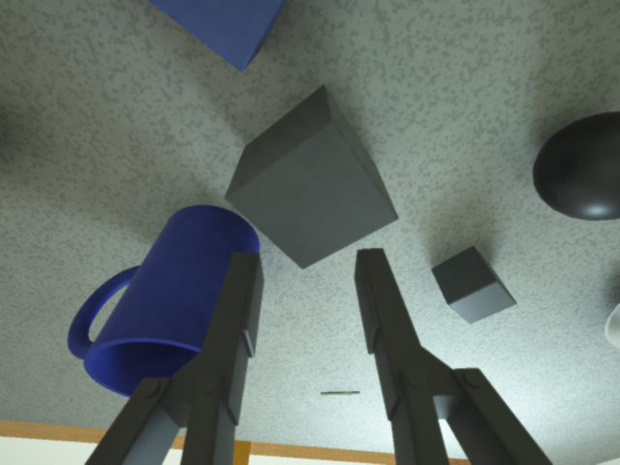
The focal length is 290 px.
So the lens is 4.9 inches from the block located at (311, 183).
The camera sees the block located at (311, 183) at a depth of 4.9 inches.
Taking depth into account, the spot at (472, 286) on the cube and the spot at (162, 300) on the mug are 7.9 inches apart.
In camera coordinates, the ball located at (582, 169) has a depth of 5.5 inches.
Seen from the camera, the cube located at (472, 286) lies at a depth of 8.2 inches.
